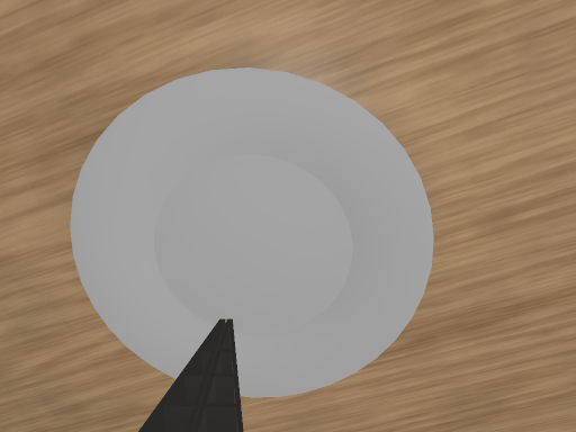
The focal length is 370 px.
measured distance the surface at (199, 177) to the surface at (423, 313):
7.7 in.
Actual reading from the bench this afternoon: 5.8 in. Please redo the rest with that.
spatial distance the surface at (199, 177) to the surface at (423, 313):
5.8 in.
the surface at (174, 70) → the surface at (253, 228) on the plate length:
3.4 in.
